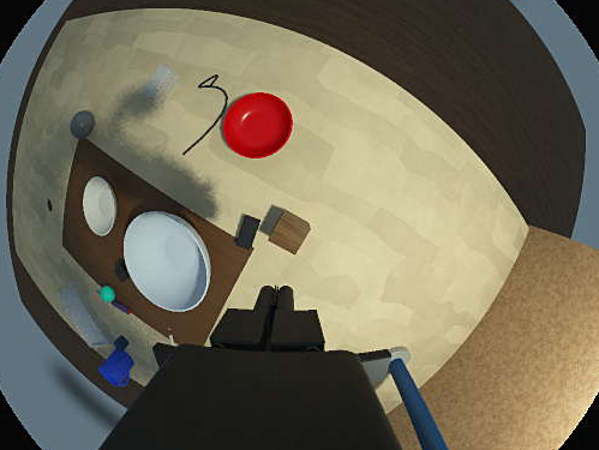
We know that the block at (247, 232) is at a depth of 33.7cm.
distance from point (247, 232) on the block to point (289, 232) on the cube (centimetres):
7.6
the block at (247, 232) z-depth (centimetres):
33.7
